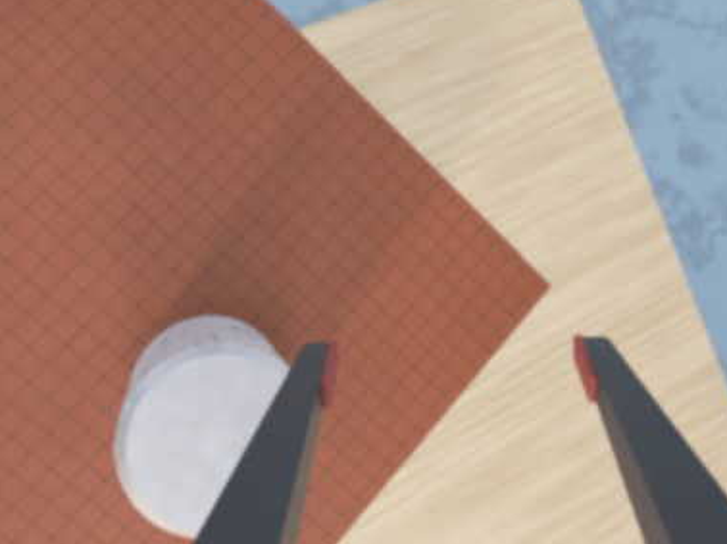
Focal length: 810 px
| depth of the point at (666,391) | 48 cm. |
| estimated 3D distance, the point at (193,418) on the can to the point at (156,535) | 14 cm. |
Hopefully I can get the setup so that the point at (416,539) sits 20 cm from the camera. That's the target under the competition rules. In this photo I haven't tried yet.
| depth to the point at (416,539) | 45 cm. |
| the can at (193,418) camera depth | 31 cm. |
